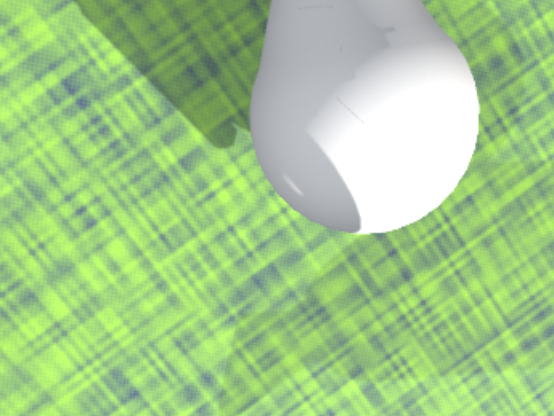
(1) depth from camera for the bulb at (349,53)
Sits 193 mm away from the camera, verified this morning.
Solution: 193 mm
